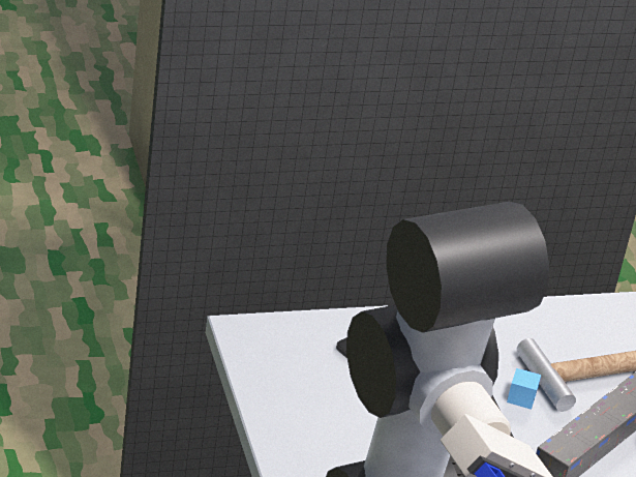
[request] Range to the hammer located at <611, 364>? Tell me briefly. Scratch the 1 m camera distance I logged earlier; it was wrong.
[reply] Approximately 2.3 m.
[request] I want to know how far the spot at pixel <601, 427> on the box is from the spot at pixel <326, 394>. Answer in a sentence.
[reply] It comes to 0.33 m.
